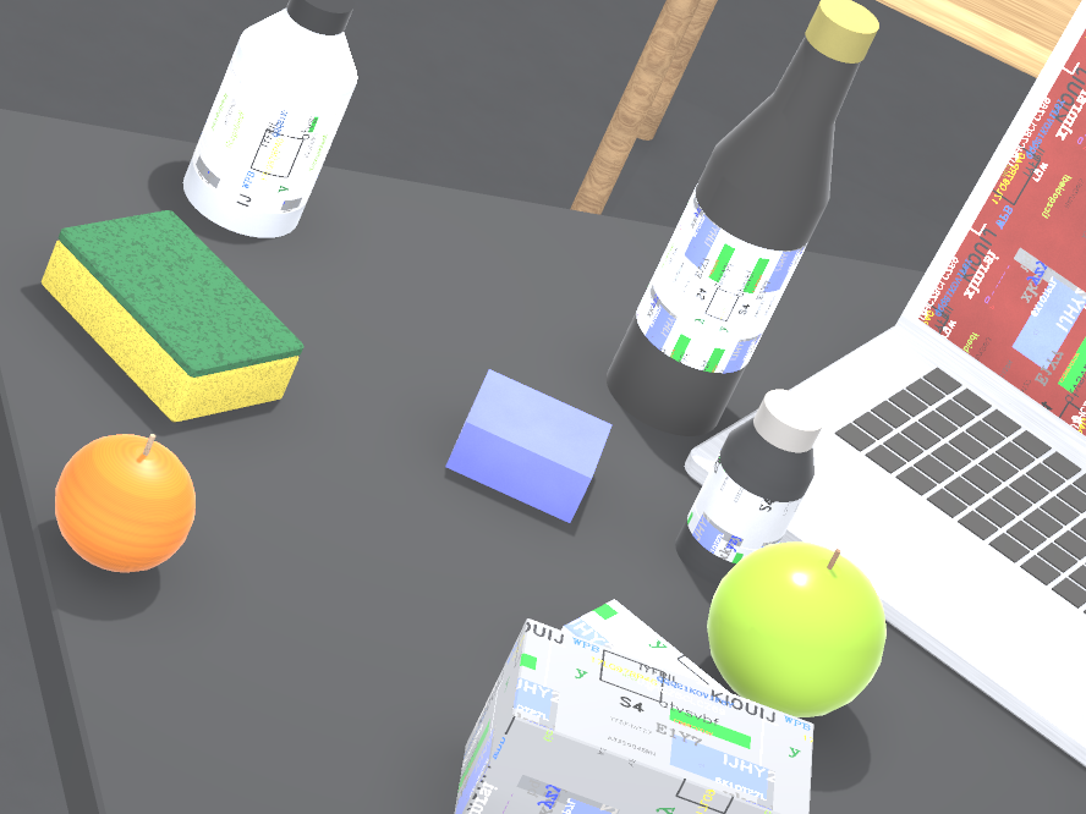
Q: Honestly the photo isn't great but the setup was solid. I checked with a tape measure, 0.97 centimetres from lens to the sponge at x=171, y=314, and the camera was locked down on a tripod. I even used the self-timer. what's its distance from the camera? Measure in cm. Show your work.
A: 0.97 centimetres can't be right, so I'll go by the picture.
Physical size ≈ 11.6 cm
Endpoints: (85, 224), (257, 403)
Size in pixels = √((257 - 85)² + (403 - 224)²) = 248 px
Focal length ≈ 4270 px
Depth = focal length × physical size / size in pixels = 4270 × 11.6 / 248 = 199.7 cm
